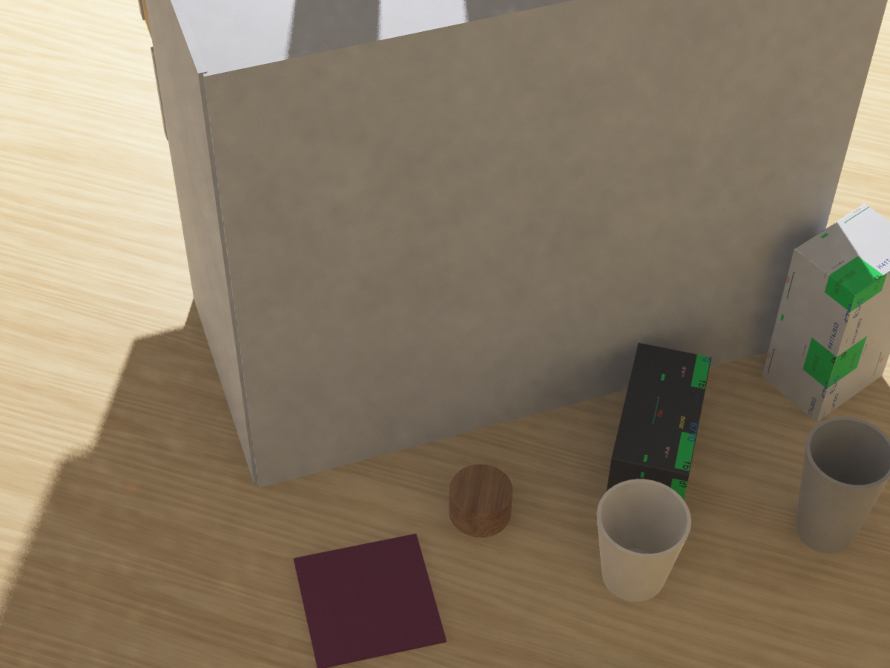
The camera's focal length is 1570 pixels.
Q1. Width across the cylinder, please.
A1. 5 cm

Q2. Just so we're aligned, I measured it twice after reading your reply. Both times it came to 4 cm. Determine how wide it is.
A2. 4 cm

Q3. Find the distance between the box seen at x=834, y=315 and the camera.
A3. 103 cm

